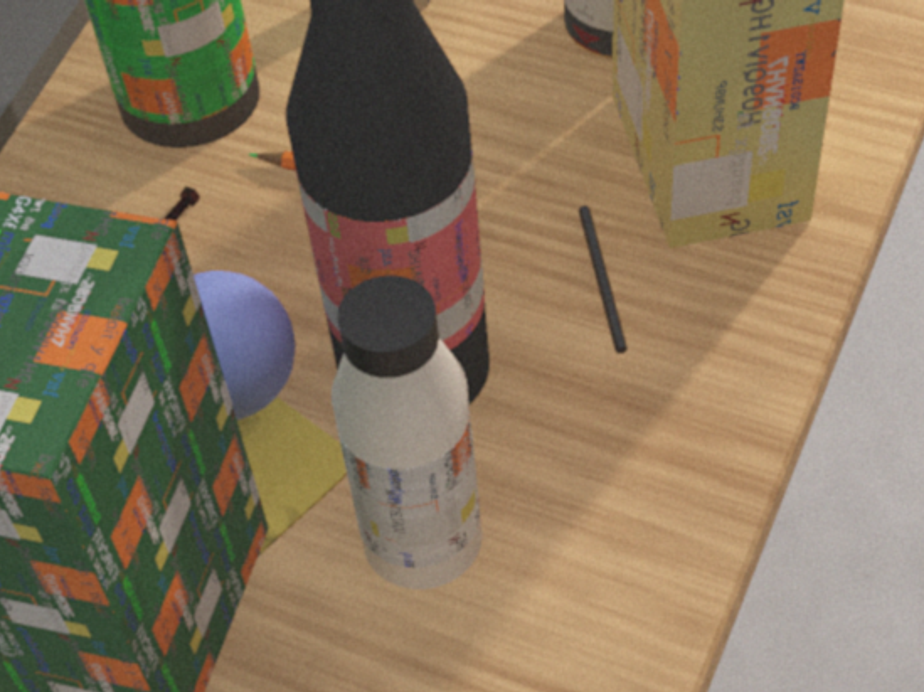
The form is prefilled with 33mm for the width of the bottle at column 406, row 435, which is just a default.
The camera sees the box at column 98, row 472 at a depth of 452mm.
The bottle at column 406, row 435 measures 42mm across.
